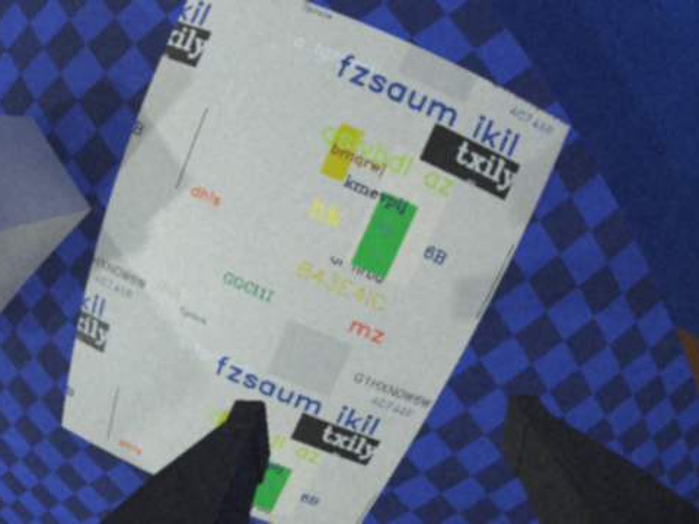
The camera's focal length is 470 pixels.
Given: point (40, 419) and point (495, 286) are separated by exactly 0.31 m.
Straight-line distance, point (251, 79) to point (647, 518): 0.23 m.
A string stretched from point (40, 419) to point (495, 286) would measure 0.31 m.
